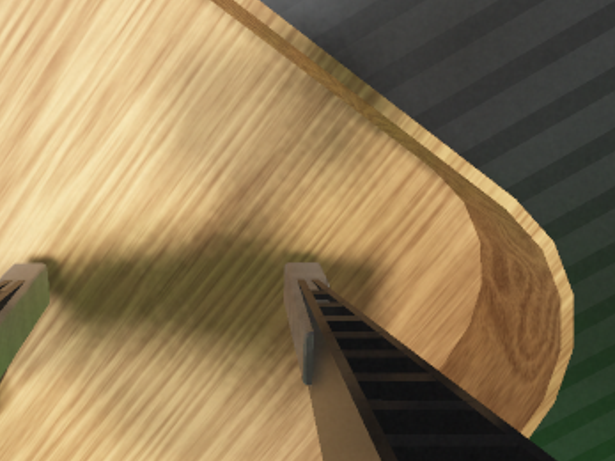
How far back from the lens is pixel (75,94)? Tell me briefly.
Maybe 120 millimetres.
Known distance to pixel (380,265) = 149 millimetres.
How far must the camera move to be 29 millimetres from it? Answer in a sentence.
Going by the figure you gave, it's 120 millimetres.
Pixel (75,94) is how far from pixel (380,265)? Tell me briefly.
91 millimetres
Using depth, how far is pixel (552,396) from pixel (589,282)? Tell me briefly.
49 millimetres
